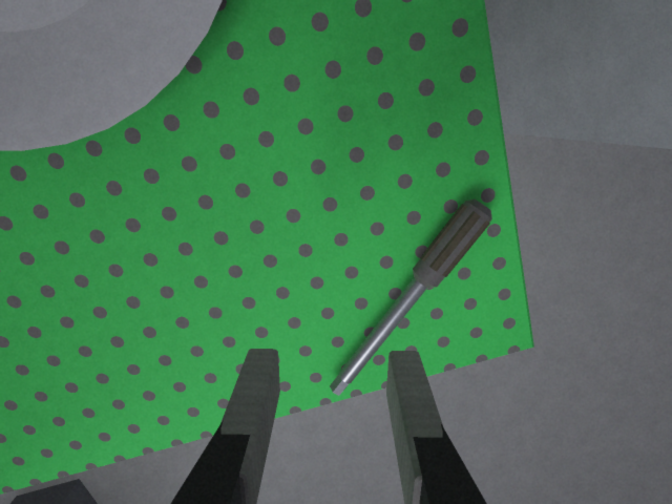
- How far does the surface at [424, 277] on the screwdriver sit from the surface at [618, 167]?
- 44.5 inches
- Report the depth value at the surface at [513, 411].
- 51 inches
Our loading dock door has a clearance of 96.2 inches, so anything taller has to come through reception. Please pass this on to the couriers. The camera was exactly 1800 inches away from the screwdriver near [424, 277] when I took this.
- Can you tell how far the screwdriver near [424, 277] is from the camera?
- It looks closer to 7.4 inches, so I'd double-check that 1800 inches.
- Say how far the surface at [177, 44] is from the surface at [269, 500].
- 62.6 inches
